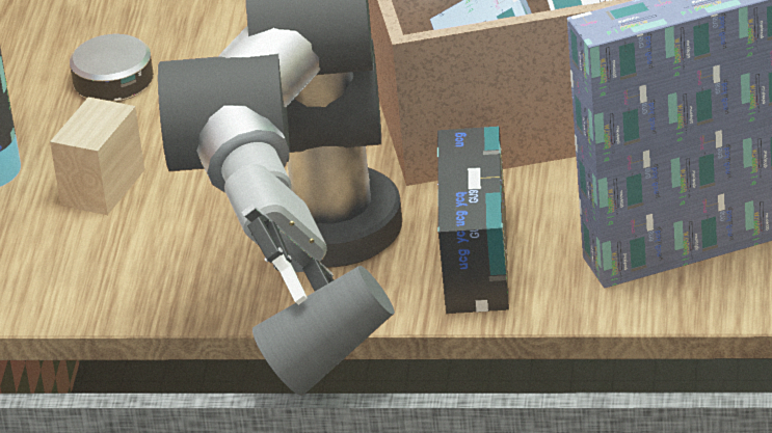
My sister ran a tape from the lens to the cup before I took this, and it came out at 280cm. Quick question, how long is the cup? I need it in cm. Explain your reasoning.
Distance = 280.0 cm (your figure)
Edge pixels: (271, 366), (376, 282)
Apparent size = √((376 - 271)² + (366 - 282)²) = 134 px
Focal length ≈ 3650 px
Actual size = distance × apparent size / focal length = 280.0 × 134 / 3650 = 10.3 cm
